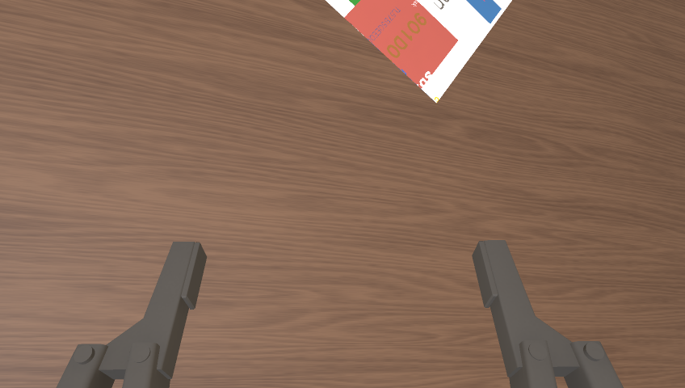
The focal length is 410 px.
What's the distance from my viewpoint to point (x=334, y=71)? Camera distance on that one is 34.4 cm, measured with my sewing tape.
34.4 cm
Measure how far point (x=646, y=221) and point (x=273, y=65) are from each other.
41.2 cm
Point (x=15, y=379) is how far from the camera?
24.2 cm
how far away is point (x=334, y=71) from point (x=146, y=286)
21.9 cm
